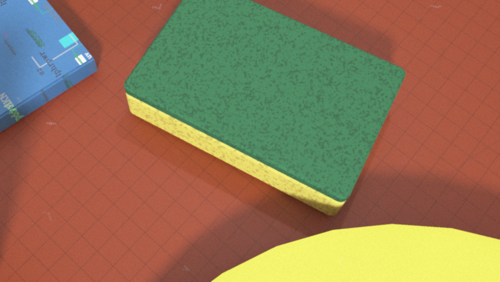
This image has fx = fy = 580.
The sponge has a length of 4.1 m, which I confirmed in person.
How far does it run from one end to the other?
It looks closer to 4.1 inches, so I'd double-check that 4.1 m.
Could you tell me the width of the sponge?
Around 2.8 inches
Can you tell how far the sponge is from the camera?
Around 9.6 inches
